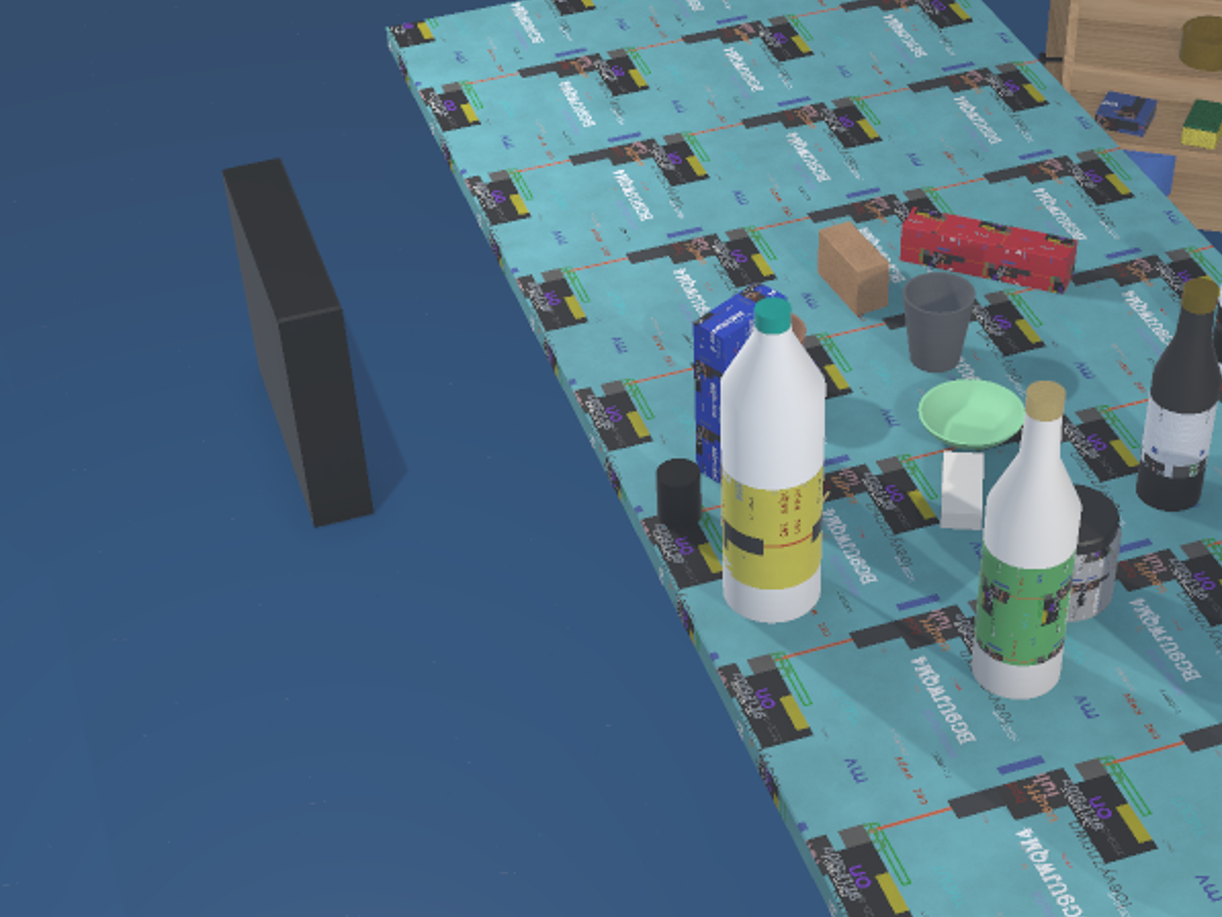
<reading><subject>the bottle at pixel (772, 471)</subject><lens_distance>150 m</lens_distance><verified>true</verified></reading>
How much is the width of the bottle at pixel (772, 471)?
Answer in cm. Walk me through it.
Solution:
150 m can't be right, so I'll go by the picture.
Depth ≈ 189.0 cm
Edges: (721, 459), (823, 459)
Size in pixels = 823 - 721 = 102 px
Focal length ≈ 2240 px
Physical size = depth × size in pixels / focal length = 189.0 × 102 / 2240 = 8.6 cm
